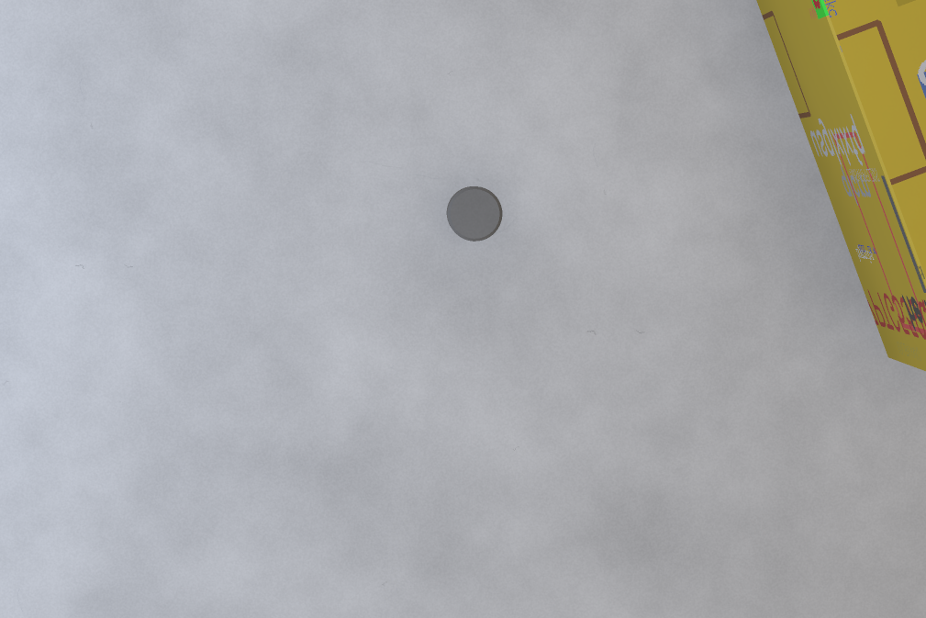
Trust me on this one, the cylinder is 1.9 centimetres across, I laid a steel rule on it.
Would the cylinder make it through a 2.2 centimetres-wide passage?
yes
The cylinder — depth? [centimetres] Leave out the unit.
68.8
